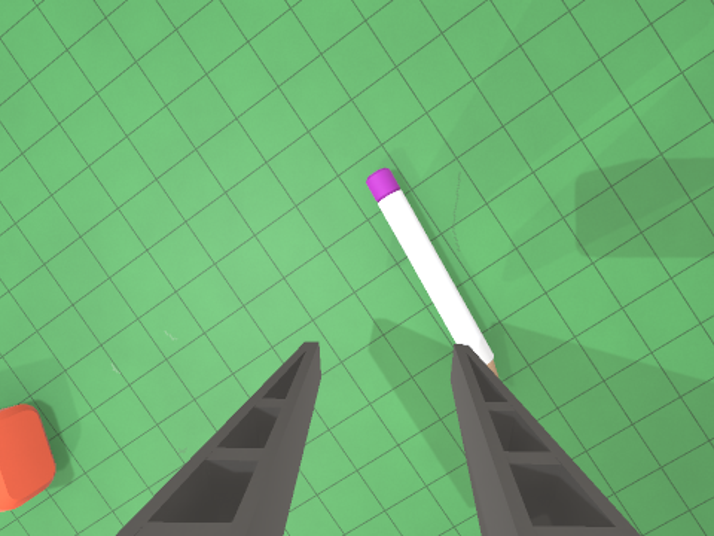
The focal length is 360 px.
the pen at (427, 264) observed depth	5 in
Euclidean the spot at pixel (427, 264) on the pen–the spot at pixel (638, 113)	3.7 in
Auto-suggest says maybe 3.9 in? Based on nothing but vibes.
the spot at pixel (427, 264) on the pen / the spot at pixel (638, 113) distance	3.7 in
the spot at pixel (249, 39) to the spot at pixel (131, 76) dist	1.9 in
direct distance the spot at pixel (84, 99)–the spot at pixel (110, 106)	0.5 in
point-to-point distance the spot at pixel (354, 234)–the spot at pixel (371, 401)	2.6 in
